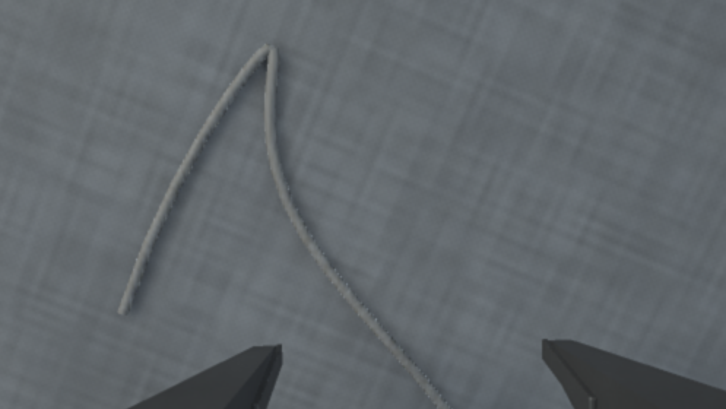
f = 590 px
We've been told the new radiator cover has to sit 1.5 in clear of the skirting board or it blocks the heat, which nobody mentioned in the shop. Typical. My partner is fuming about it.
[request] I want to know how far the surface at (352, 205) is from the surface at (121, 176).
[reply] 2.9 in
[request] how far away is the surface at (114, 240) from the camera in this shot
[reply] 7.5 in
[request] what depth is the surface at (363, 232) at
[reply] 7.5 in
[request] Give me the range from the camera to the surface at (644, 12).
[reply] 7.1 in
